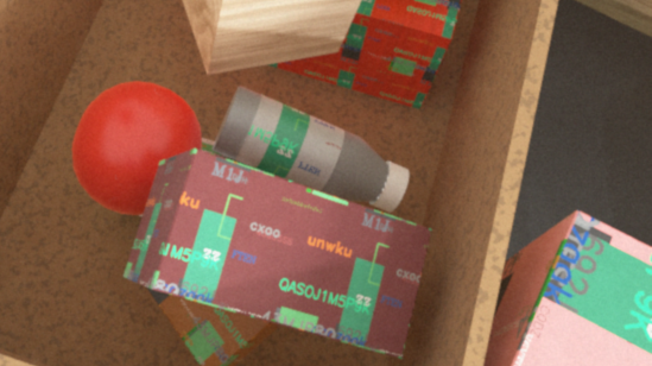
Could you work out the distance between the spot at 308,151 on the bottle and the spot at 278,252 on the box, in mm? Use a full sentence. The spot at 308,151 on the bottle and the spot at 278,252 on the box are 127 mm apart.
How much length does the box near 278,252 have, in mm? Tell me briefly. Along its longest axis, the box near 278,252 measures 139 mm.
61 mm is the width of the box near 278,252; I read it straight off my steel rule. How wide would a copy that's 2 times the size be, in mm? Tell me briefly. Going by the figure you gave, it's 122 mm.
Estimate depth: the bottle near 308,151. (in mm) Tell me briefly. The bottle near 308,151 is at a depth of 446 mm.
